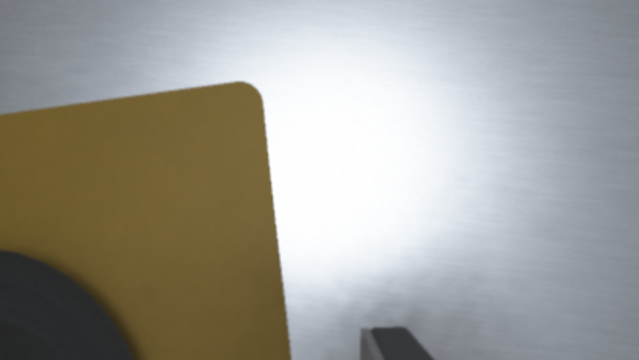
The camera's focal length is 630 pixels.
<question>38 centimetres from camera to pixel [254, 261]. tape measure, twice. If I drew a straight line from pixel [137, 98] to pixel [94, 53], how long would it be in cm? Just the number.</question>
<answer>4.3</answer>
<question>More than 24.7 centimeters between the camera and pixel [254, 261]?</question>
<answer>Yes</answer>
